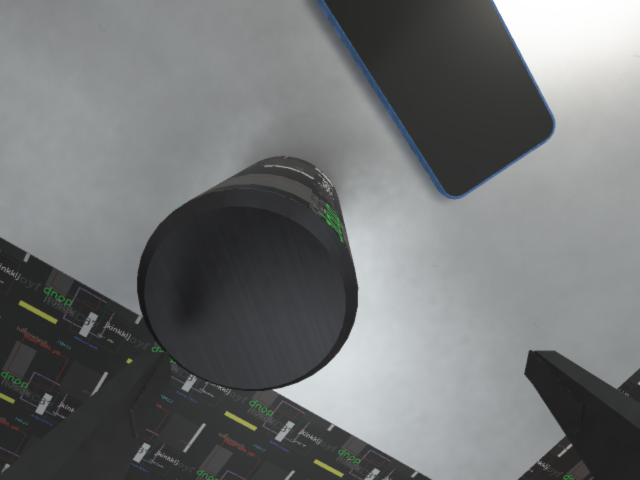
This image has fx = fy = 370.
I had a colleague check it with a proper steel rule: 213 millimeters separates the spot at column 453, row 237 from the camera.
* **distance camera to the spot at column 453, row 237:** 213 millimeters
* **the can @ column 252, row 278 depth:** 98 millimeters
